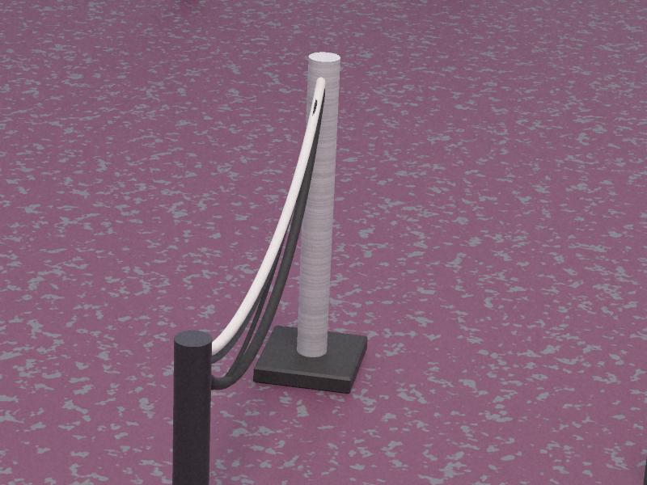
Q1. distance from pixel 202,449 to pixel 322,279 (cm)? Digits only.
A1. 41

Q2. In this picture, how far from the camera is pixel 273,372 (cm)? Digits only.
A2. 153

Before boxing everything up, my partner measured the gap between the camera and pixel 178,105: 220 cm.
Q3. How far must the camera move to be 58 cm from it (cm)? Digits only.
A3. 162

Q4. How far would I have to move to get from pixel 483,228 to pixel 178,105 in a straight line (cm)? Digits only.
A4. 47

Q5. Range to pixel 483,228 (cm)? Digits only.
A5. 189

